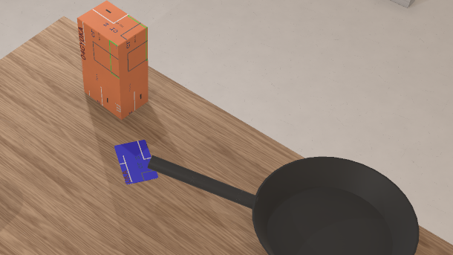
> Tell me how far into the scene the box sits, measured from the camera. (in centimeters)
Close to 118 cm.
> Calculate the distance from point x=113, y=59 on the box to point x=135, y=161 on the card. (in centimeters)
Looks like 16.9 cm.
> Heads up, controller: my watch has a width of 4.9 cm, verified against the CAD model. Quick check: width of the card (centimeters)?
roughly 5.3 cm
